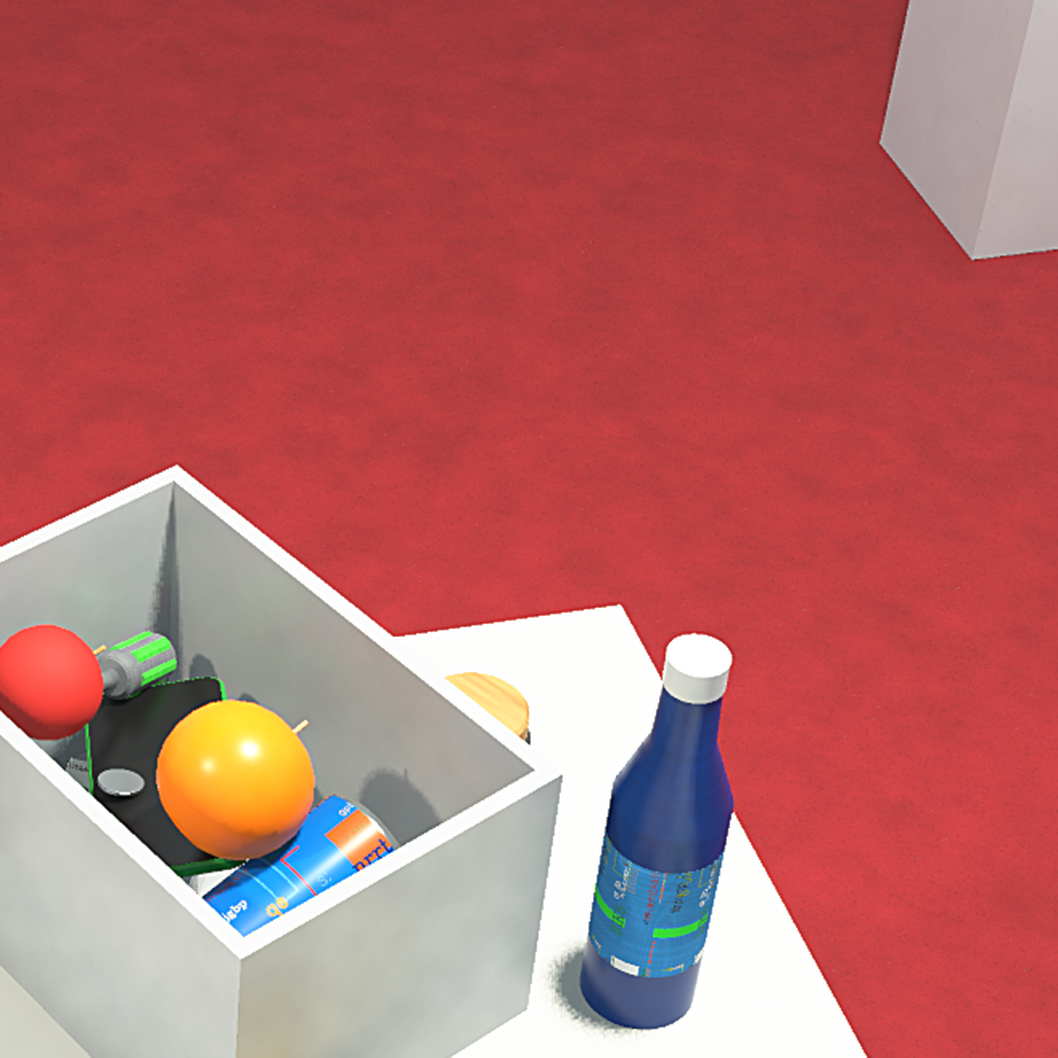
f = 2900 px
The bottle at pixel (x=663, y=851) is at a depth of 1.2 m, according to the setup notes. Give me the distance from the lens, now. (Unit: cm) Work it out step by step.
Distance ≈ 120.0 cm (from the question)
Answer: 120.0 cm
